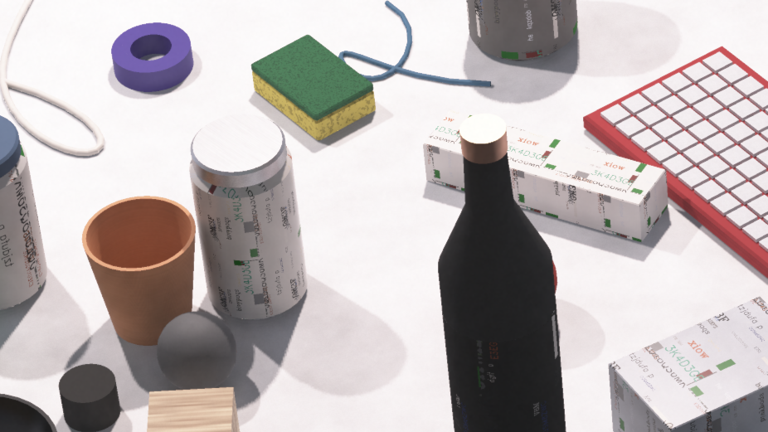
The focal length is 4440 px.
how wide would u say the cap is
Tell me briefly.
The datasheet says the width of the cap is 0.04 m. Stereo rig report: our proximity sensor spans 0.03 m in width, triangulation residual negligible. Based on your figure, 0.04 m.
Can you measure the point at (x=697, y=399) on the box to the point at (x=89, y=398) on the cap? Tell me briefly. Straight line: 0.43 m.
